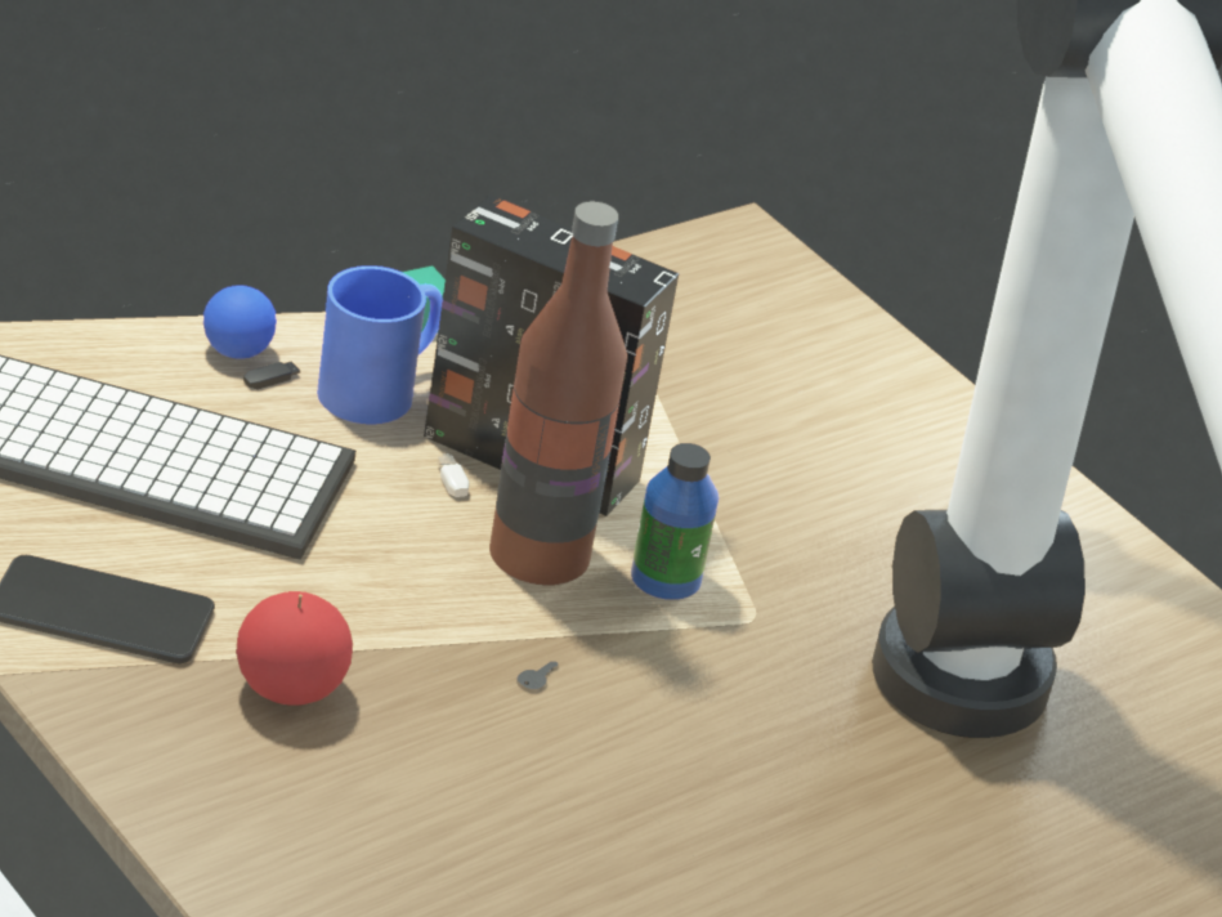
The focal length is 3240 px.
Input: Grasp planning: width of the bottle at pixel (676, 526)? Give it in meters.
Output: about 0.05m
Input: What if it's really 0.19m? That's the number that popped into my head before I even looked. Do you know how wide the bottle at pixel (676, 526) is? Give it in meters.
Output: about 0.05m
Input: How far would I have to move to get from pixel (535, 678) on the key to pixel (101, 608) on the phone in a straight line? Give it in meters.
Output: about 0.31m
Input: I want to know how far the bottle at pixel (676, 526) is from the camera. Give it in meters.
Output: about 2.35m
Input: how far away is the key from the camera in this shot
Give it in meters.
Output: about 2.29m
